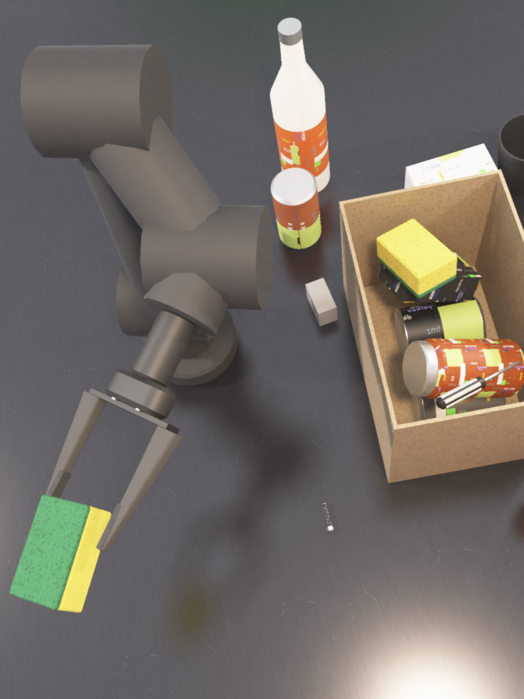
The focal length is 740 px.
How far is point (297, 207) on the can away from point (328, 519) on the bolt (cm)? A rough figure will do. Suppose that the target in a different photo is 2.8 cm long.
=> 43 cm
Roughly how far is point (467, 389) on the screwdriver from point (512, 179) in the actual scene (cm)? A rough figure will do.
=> 42 cm
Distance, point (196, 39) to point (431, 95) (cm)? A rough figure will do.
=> 45 cm
